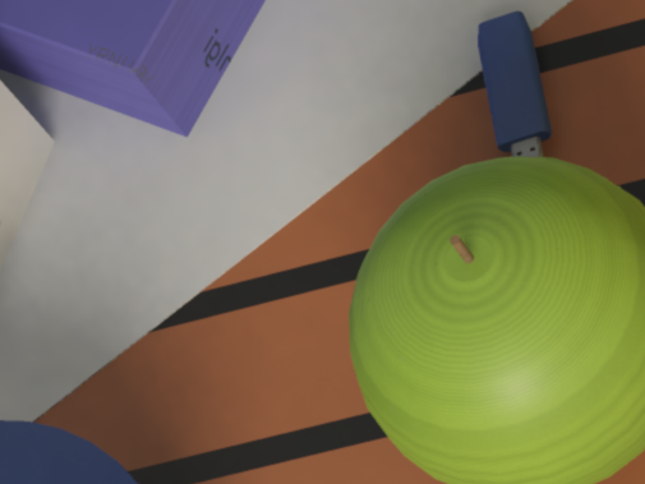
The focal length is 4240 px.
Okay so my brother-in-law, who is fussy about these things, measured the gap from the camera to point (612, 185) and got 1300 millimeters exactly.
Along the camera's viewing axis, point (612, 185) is 1300 millimeters out.
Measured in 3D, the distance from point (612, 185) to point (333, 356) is 137 millimeters.
